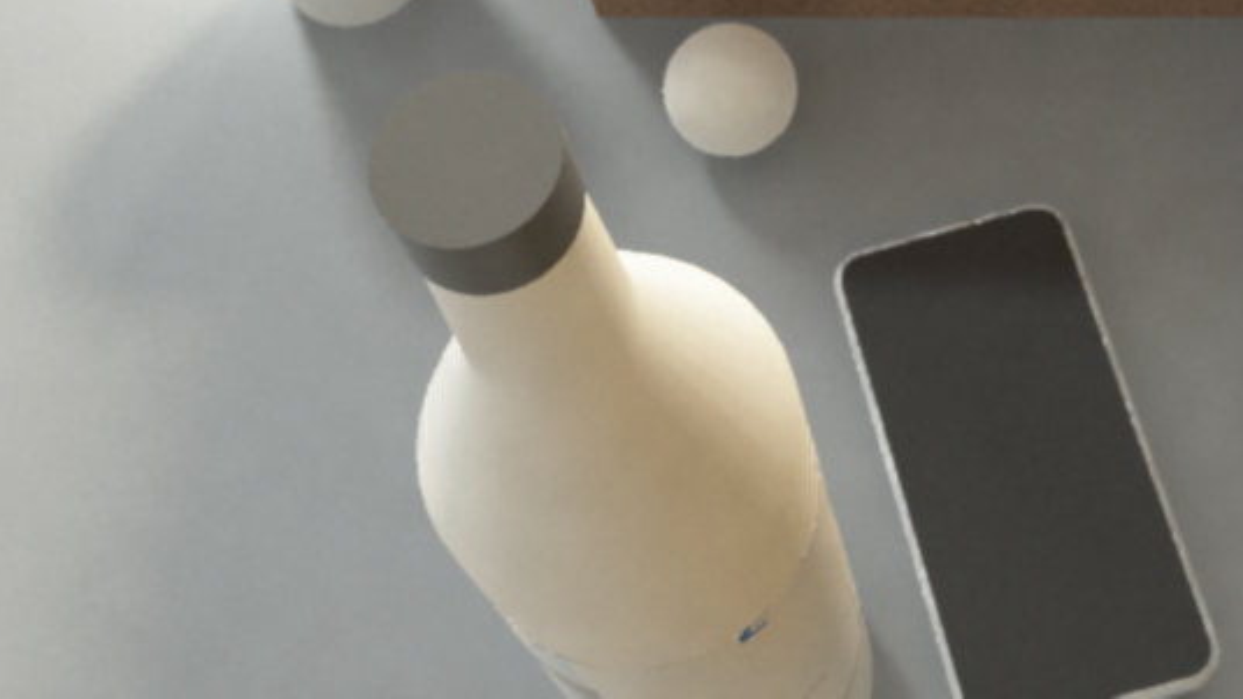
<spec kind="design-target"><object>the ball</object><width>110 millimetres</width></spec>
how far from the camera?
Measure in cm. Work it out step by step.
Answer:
True size ≈ 3.8 cm
Opposite edges: (665, 89), (795, 89)
Apparent size = 795 - 665 = 130 px
Focal length ≈ 2160 px
Depth = focal length · true size / apparent size = 2160 · 3.8 / 130 = 63.1 cm
